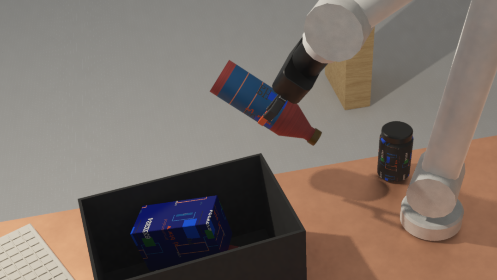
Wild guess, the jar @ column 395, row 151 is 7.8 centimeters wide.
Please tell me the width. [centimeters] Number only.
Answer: 6.2
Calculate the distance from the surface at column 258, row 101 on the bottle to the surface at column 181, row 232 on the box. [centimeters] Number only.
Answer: 28.9
